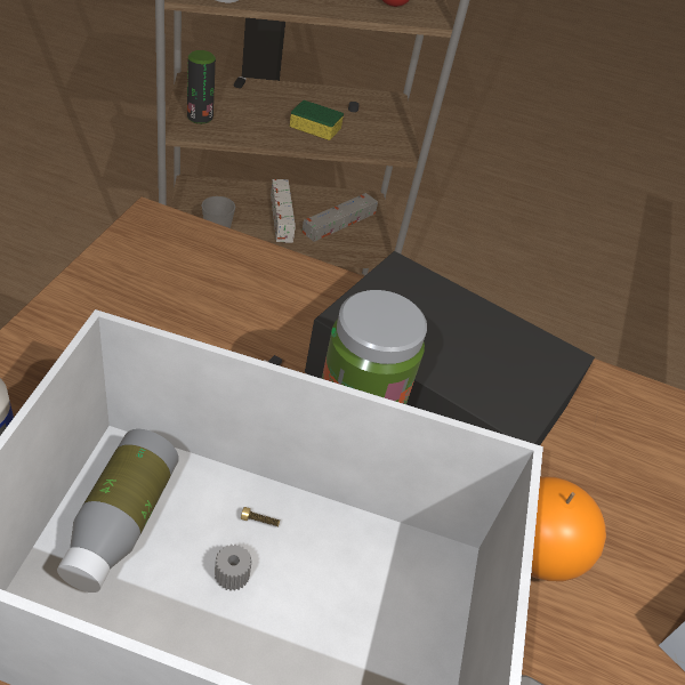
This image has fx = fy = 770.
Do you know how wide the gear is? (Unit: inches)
0.9 inches wide.

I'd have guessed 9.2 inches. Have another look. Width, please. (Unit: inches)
Around 0.9 inches, I'd say.

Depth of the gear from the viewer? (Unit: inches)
About 19.6 inches.

